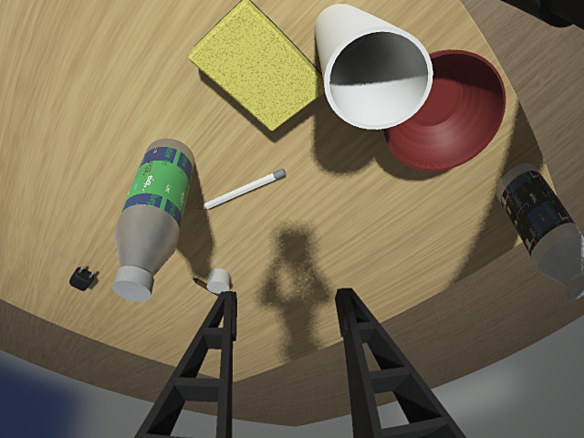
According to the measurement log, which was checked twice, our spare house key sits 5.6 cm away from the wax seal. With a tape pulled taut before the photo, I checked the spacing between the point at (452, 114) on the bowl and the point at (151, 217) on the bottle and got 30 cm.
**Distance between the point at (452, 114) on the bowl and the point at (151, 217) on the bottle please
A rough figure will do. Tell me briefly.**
Using the given value, 30 cm.

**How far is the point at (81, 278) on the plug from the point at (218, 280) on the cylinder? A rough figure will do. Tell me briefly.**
Straight line: 22 cm.

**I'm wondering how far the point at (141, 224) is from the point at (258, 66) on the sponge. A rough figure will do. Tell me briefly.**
I get 15 cm.

